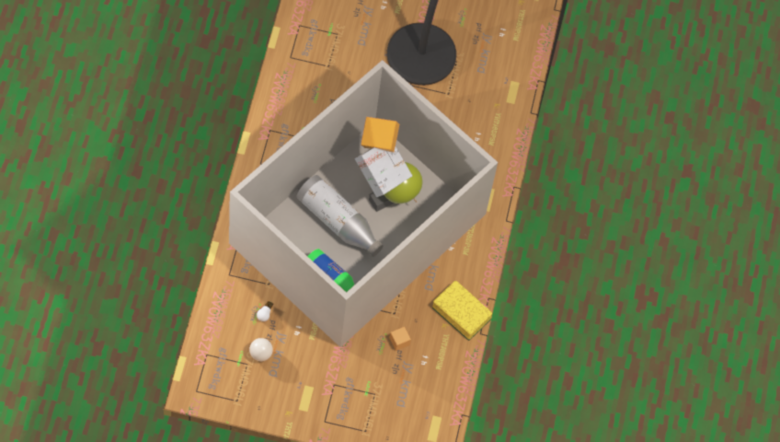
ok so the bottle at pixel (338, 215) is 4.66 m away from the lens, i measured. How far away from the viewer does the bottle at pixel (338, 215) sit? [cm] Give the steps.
Depth = 466.0 cm (as stated)
So the depth is 466.0 cm.
